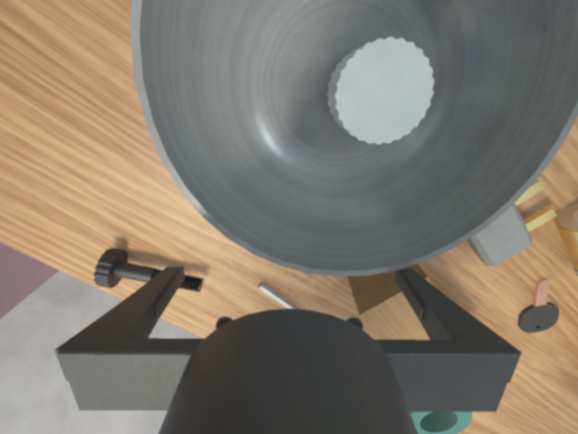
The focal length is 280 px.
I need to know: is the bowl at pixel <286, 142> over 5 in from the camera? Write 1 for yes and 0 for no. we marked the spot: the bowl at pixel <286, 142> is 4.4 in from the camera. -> 0
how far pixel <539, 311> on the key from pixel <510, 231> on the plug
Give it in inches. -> 2.8 in
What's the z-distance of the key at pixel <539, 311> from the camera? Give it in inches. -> 6 in
